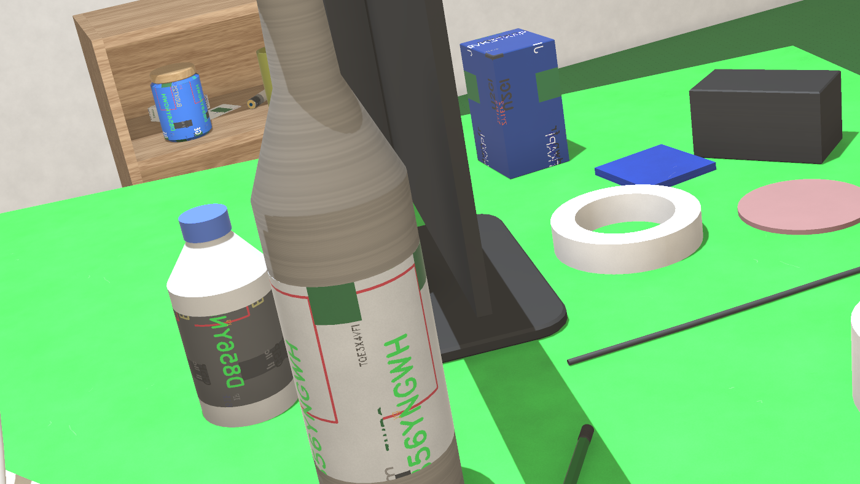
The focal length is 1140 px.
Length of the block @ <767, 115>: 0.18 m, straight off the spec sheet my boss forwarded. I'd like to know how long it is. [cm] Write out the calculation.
Physical size = 18.0 cm (given)
There's nothing to calculate: the length is 18.0 cm.
